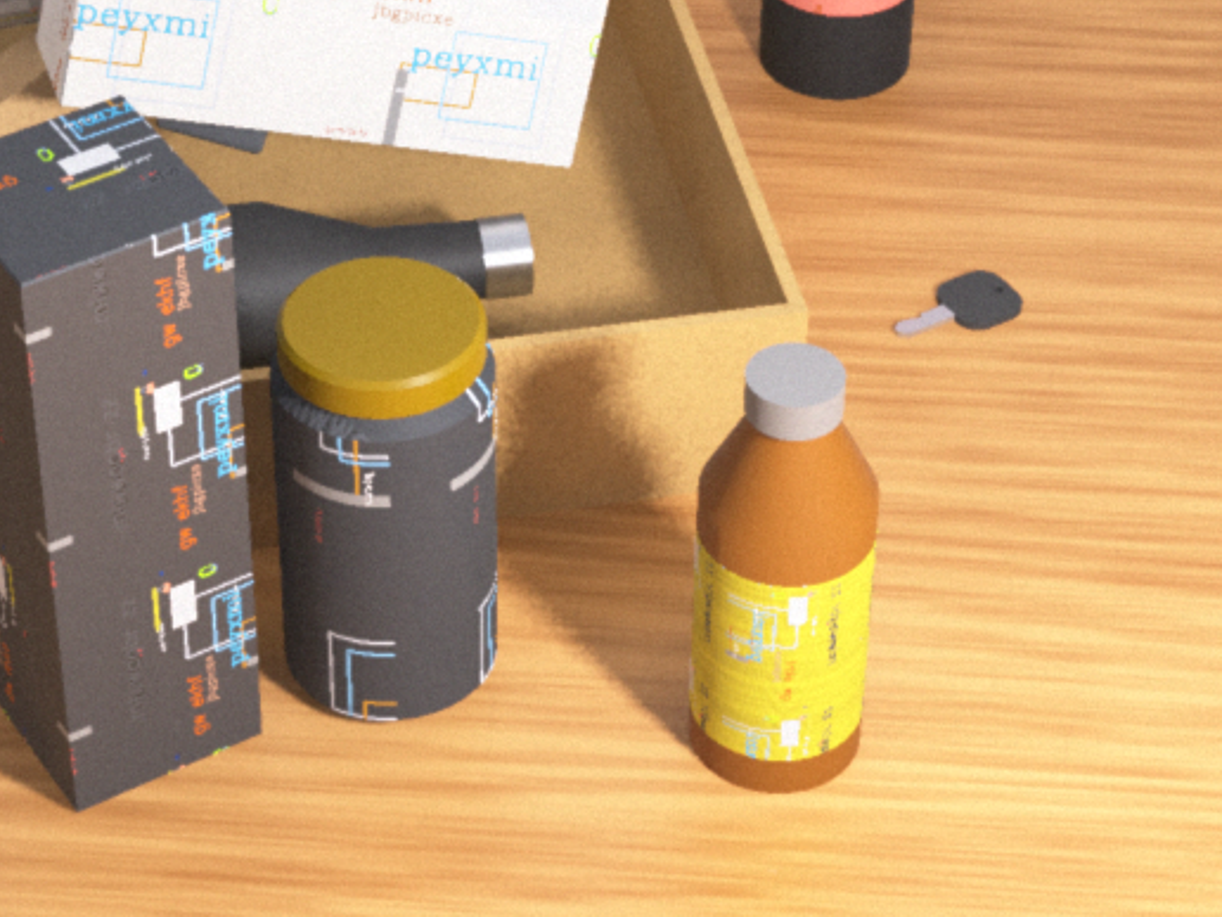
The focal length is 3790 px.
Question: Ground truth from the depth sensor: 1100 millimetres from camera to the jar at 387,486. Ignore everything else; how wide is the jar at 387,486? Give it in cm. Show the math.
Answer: Distance = 110.0 cm (as stated)
Opposite edges: (276, 491), (496, 484)
Span in pixels = sqrt((496 - 276)^2 + (491 - 484)^2) = 220 px
Physical span = distance * span in pixels / focal length = 110.0 * 220 / 3790 = 6.4 cm
